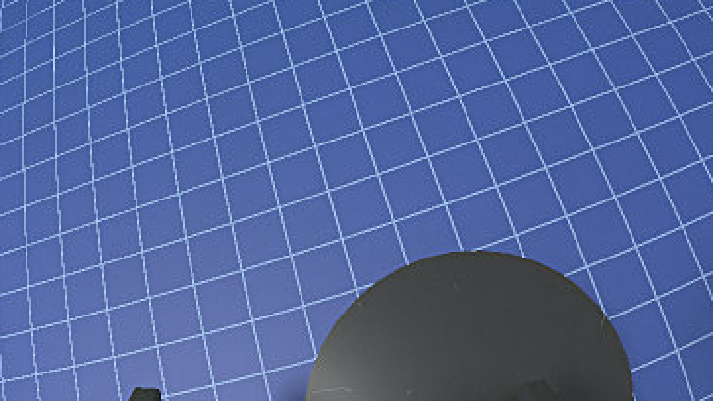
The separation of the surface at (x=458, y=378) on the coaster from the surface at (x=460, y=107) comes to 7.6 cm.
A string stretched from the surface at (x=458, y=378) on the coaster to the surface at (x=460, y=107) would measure 7.6 cm.
